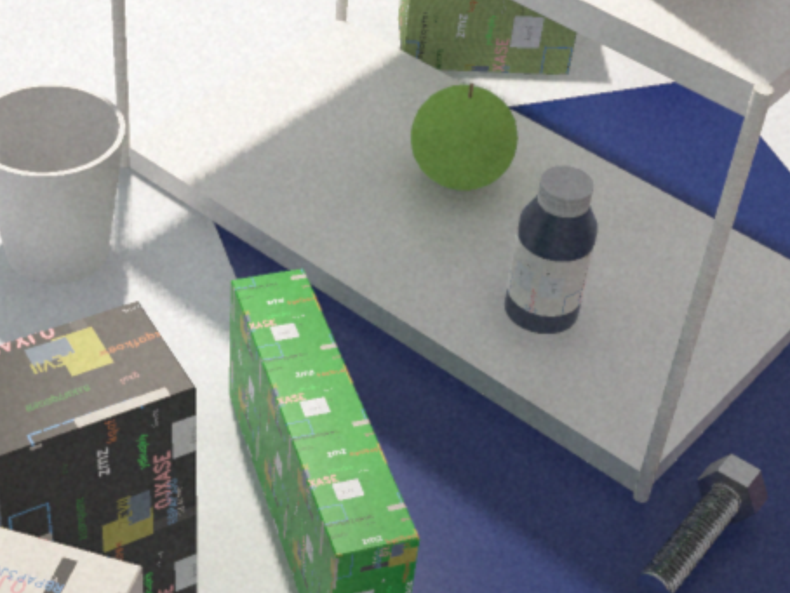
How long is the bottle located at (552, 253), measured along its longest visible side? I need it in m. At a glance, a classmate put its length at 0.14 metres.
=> 0.103 metres
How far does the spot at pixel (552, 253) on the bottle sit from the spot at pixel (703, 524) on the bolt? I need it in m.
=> 0.173 metres
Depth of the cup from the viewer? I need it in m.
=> 0.894 metres
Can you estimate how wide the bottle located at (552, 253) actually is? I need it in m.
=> 0.042 metres
